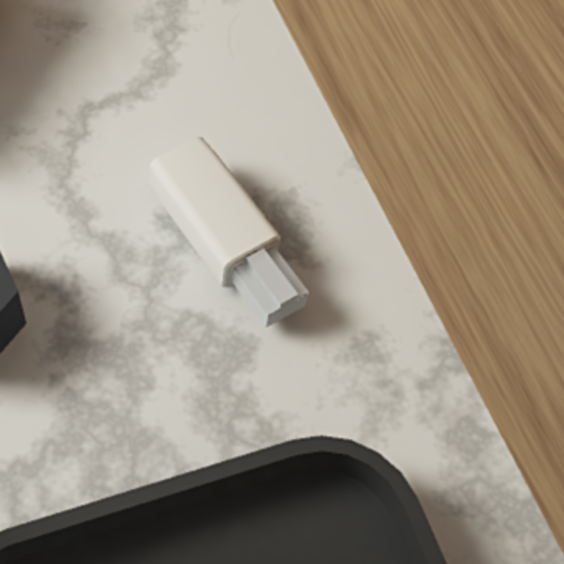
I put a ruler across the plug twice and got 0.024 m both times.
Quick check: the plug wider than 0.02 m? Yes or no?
Yes.
